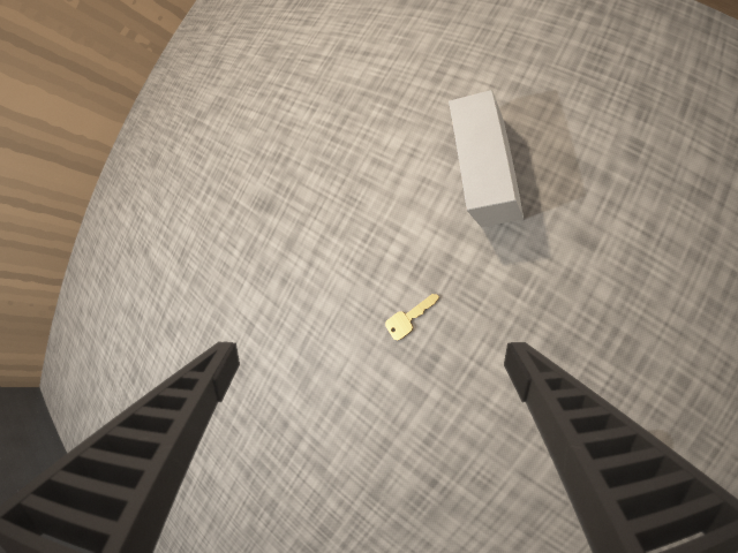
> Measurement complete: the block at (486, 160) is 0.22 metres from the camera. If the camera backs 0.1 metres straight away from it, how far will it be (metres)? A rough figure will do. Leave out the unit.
0.32
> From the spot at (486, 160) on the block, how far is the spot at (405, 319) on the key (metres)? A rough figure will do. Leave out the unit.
0.11
